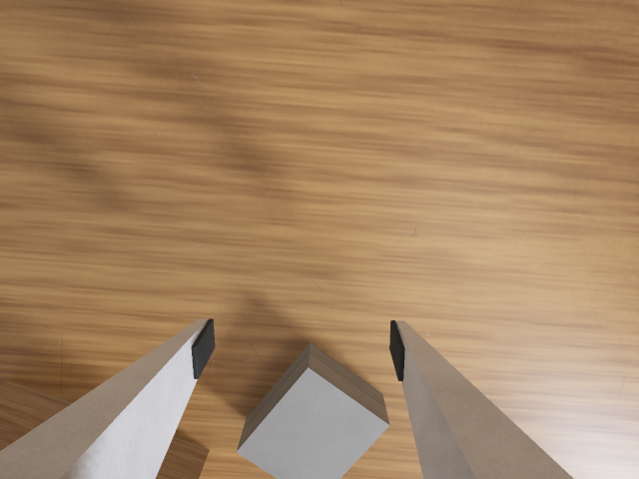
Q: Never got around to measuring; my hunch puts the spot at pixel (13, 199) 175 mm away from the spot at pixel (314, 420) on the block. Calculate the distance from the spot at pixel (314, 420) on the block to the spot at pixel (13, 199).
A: About 169 mm
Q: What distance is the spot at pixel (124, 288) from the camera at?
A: About 206 mm
